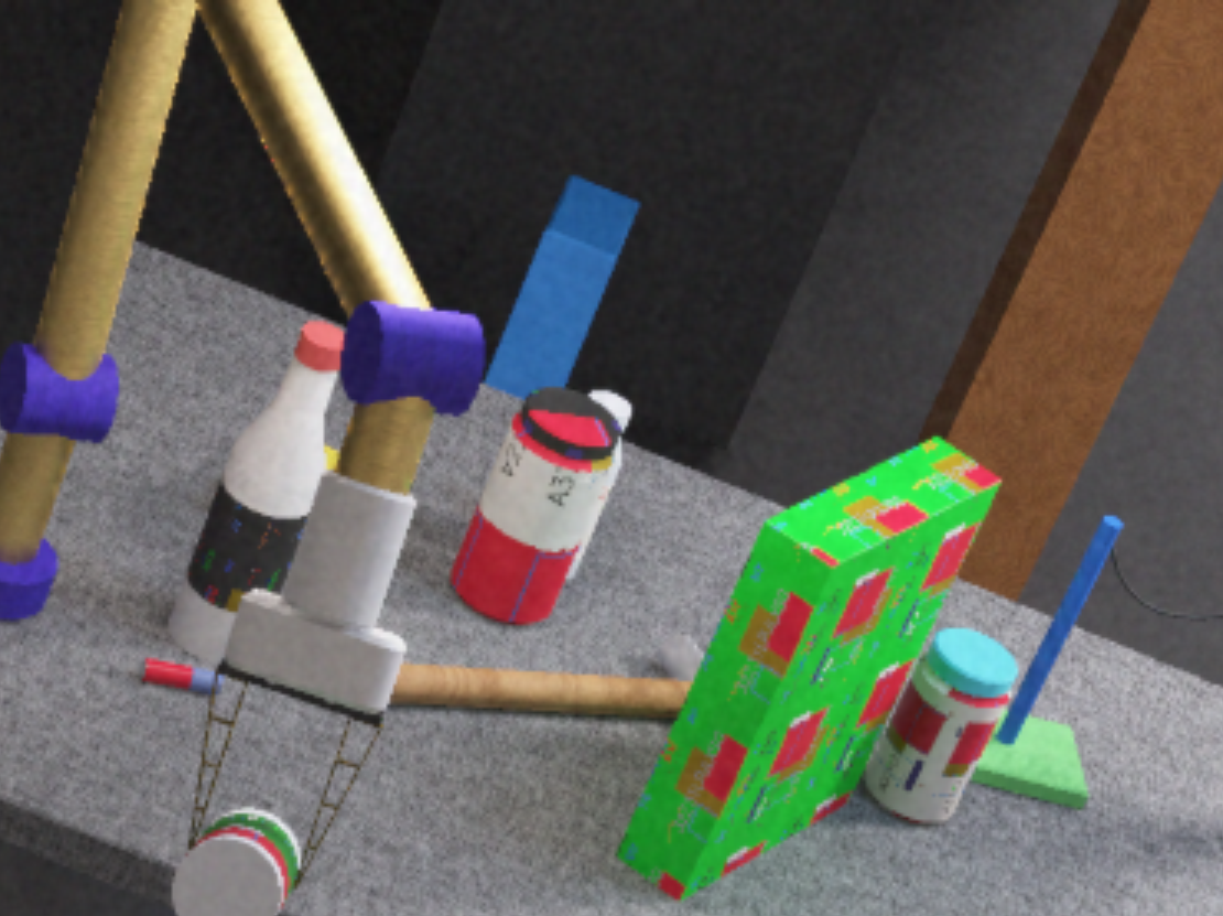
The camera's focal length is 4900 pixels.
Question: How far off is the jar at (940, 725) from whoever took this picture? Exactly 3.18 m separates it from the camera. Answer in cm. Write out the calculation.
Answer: Distance from the camera ≈ 318.0 cm, as given
There's nothing to calculate: the depth is 318.0 cm.
